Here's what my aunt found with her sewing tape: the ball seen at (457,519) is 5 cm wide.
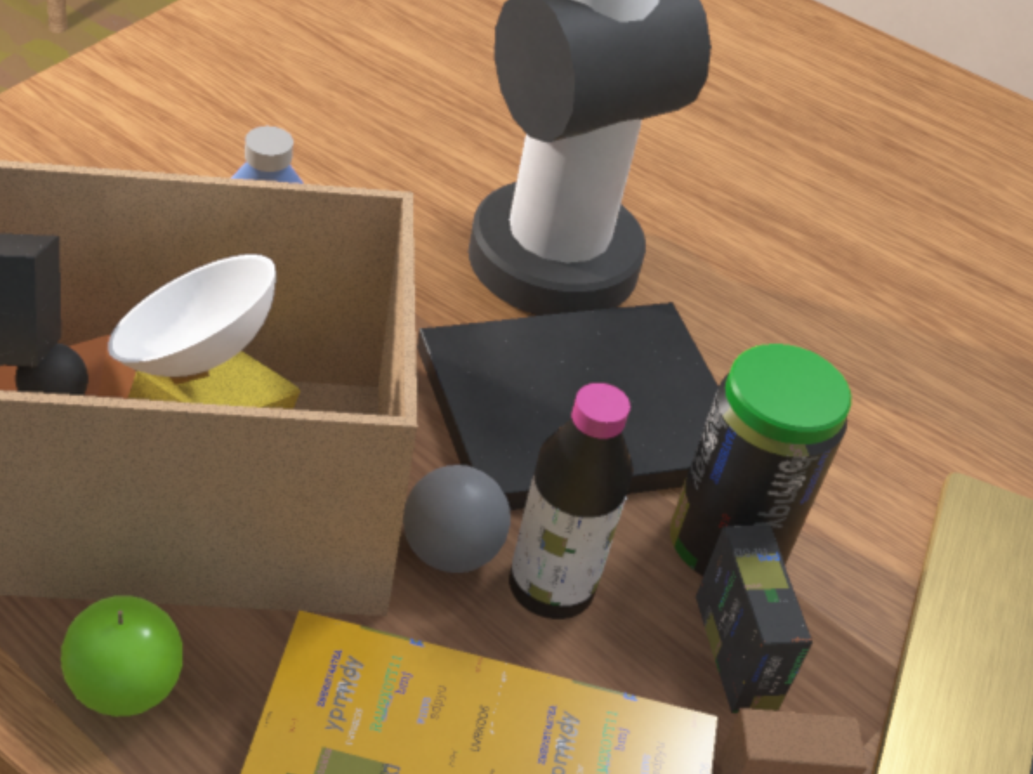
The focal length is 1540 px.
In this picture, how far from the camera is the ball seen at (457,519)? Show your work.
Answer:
Actual size: about 5.0 cm (from the question)
Endpoints: (419, 481), (494, 556)
Size in pixels = sqrt((494 - 419)^2 + (556 - 481)^2) = 106 px
Depth = focal length * actual size / size in pixels = 1540 * 5.0 / 106 = 72.6 cm
